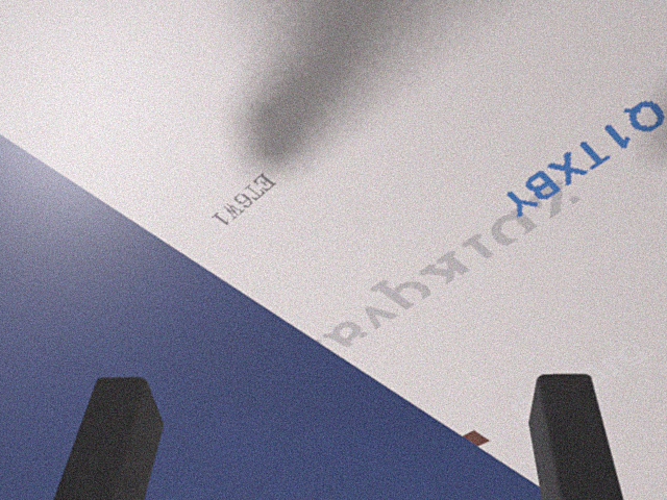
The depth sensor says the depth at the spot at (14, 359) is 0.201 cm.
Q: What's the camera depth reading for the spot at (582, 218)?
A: It's roughly 0.161 m from the lens.
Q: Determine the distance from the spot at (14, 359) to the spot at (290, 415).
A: About 0.078 m.
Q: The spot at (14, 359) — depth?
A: 0.201 cm can't be right. It looks like about 0.201 m.
